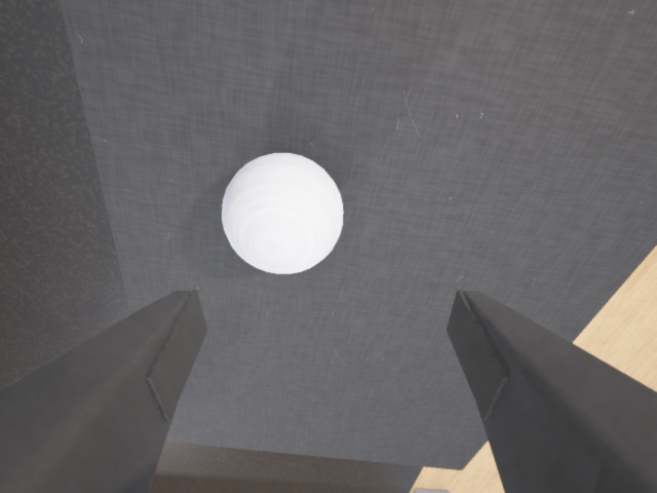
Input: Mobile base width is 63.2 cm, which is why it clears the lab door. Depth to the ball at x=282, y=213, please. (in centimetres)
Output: 15
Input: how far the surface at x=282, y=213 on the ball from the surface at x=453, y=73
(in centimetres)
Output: 11.8
